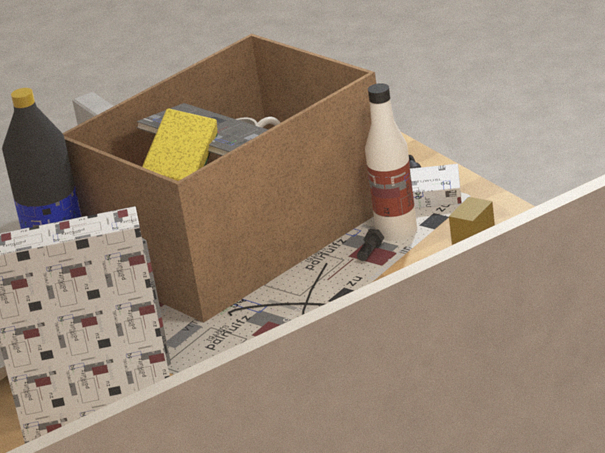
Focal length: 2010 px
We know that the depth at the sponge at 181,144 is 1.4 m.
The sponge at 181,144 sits 1.4 m from the camera.
